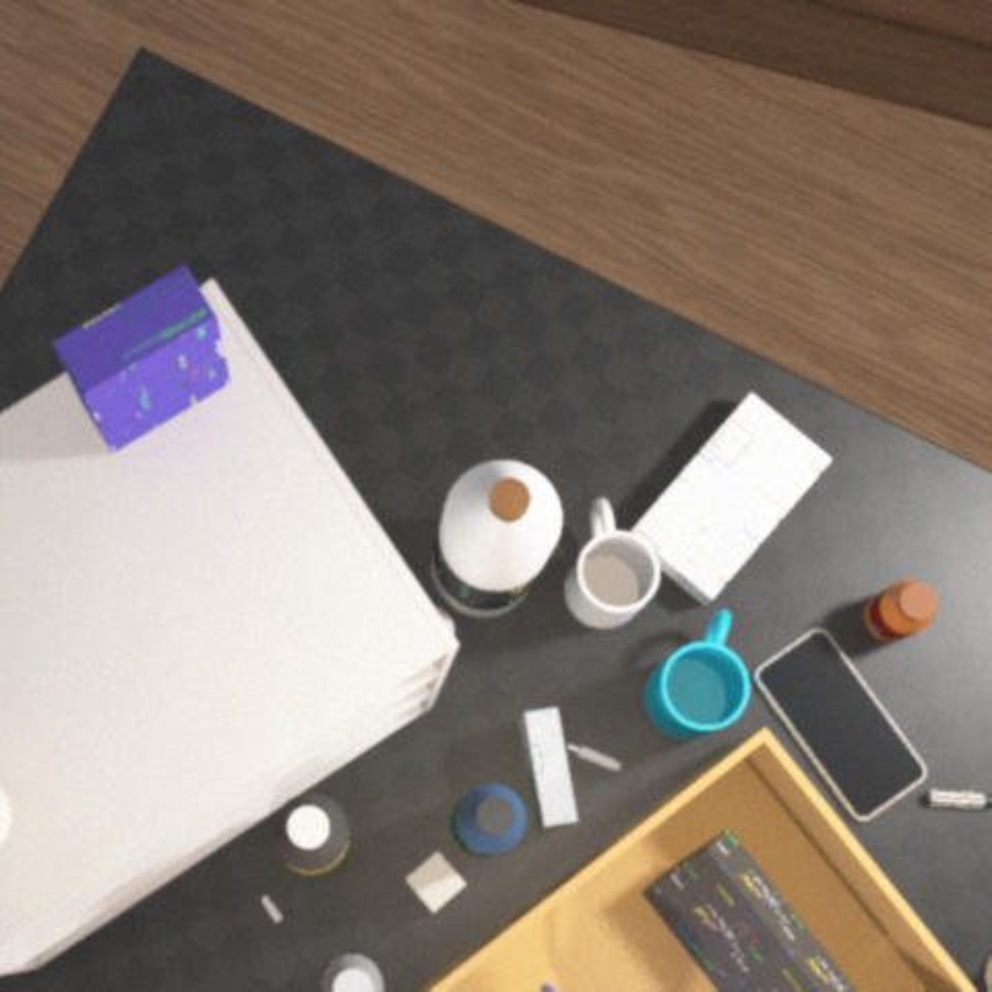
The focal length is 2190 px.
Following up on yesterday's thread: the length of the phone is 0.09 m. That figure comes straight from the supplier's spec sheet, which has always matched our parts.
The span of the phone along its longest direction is 0.09 m.
